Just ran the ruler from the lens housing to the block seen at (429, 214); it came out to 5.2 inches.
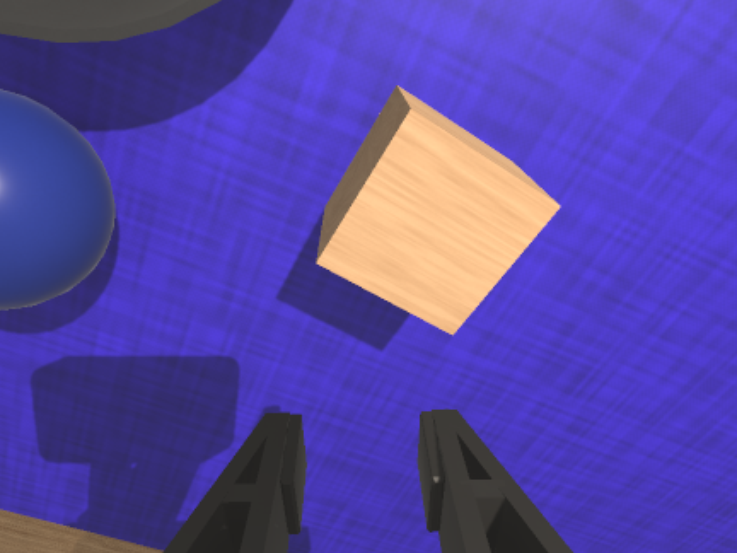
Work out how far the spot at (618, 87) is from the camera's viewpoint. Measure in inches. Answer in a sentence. In camera coordinates, the spot at (618, 87) has a depth of 6.5 inches.
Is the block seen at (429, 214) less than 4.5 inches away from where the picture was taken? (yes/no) no
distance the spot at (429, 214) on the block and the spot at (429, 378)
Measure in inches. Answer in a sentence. From the spot at (429, 214) on the block to the spot at (429, 378) it is 4.1 inches.
